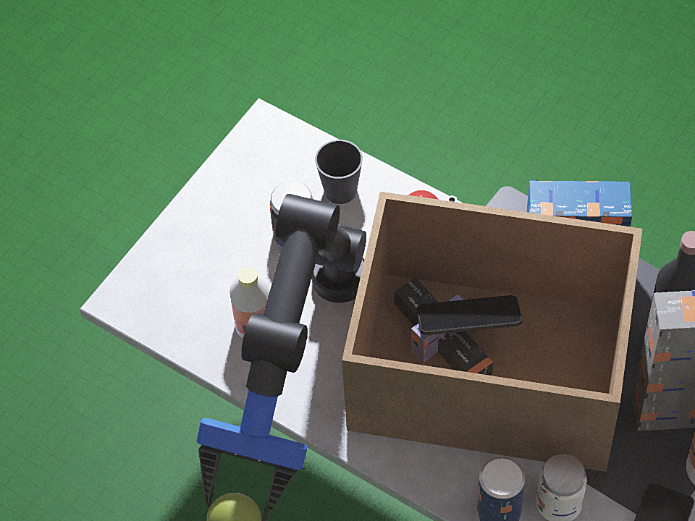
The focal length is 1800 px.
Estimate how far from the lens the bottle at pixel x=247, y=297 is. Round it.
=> 2.8 m
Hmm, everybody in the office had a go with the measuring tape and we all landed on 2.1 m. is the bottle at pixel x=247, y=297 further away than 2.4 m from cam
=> No
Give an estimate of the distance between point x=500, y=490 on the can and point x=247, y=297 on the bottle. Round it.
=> 0.4 m
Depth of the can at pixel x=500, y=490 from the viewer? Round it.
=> 2 m
